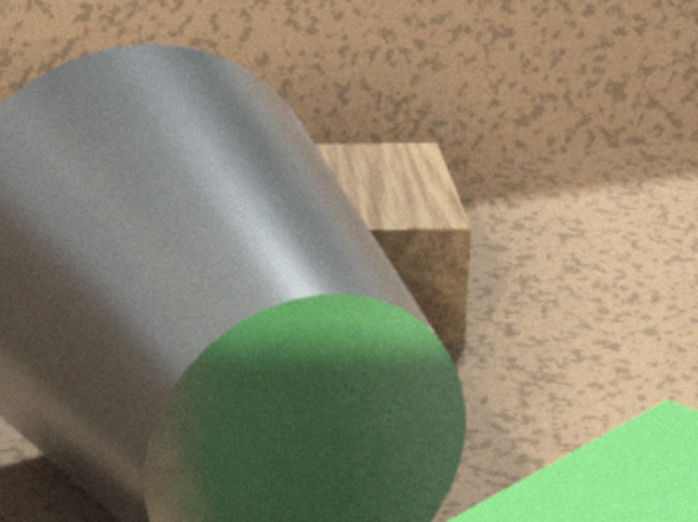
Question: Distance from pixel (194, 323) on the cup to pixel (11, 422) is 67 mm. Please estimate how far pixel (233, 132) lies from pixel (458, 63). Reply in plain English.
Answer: I get 174 mm.

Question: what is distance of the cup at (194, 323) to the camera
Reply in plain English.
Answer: Depth: 421 mm.

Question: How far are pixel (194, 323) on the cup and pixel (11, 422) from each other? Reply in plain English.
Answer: You said it's 67 mm.

